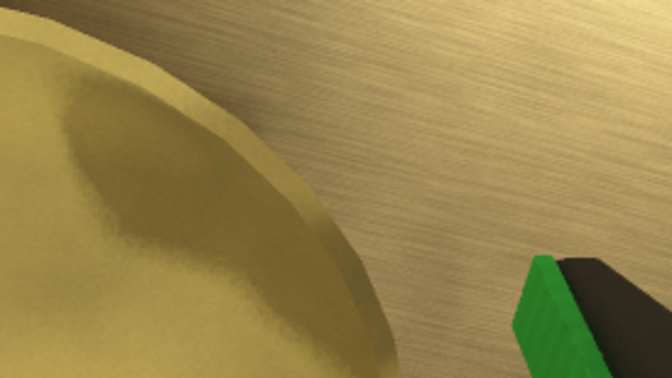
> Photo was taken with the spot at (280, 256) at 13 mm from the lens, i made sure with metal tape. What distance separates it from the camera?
Roughly 12.9 centimeters. The 13 mm figure must have the wrong number or unit.
